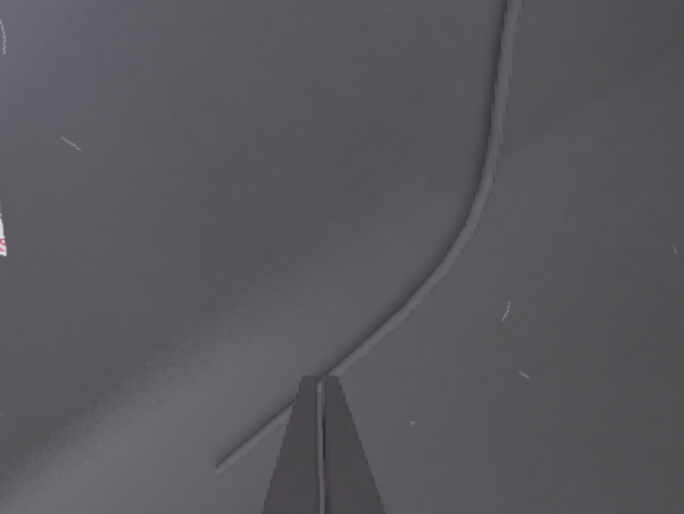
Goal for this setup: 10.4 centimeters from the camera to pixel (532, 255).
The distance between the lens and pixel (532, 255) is 18.3 centimeters.
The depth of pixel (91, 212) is 16.1 centimeters.
